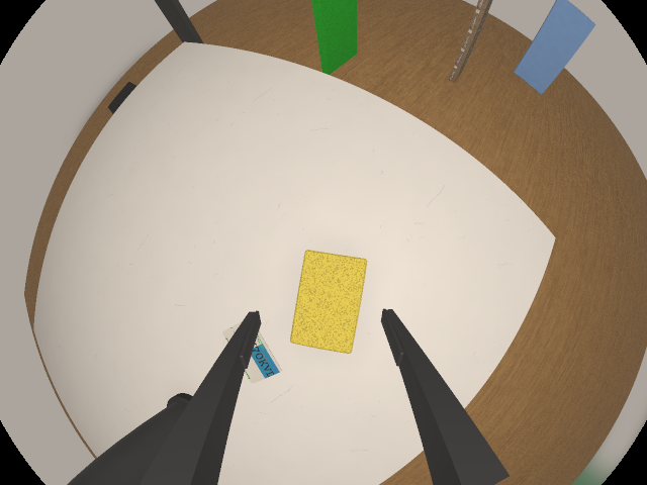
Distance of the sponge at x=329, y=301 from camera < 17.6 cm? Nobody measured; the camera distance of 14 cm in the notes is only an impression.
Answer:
nope
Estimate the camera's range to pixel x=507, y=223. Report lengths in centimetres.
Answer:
27.3 cm from the camera.
